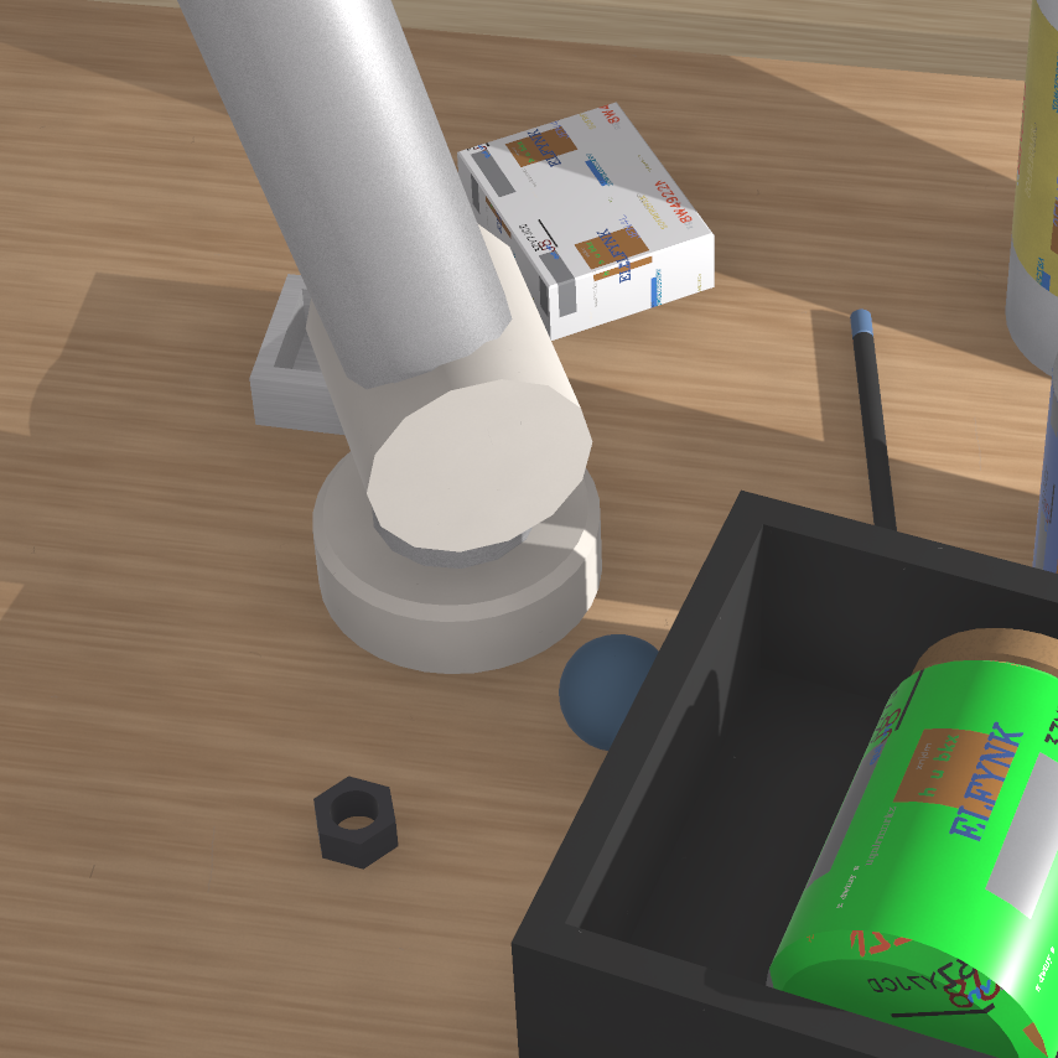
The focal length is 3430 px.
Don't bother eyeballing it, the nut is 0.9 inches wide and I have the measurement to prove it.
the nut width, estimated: 0.9 inches
